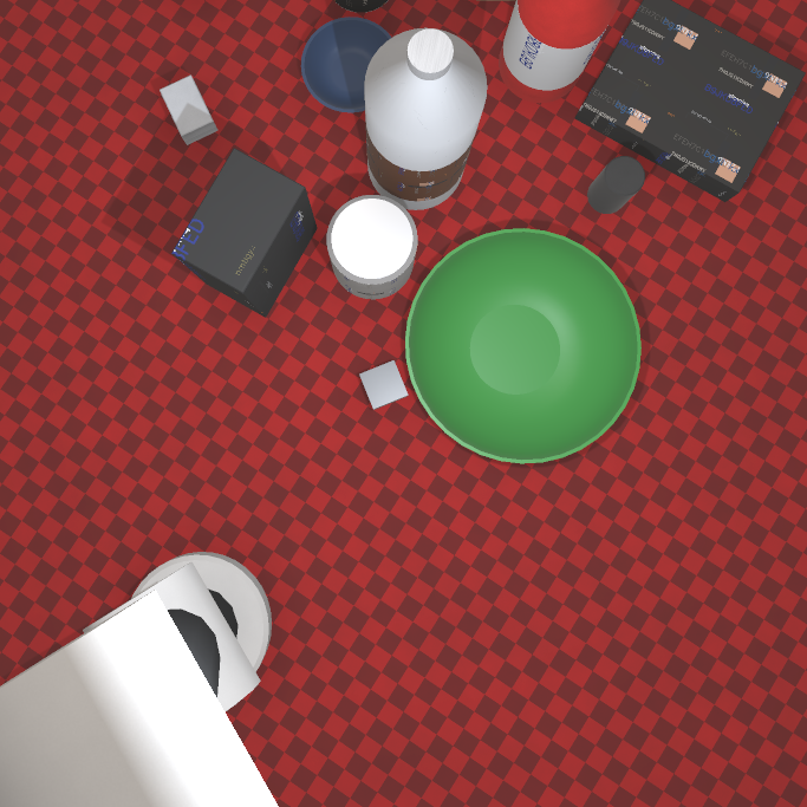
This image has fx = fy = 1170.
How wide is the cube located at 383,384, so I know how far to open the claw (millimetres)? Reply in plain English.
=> 32 mm or so.
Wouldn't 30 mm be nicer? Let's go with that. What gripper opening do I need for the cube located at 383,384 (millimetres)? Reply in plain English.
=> Maybe 32 mm.
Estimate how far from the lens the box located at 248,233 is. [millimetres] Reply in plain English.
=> Roughly 876 mm from the viewpoint.
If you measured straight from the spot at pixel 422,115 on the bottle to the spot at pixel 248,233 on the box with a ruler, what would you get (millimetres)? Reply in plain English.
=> Estimated: 166 mm.
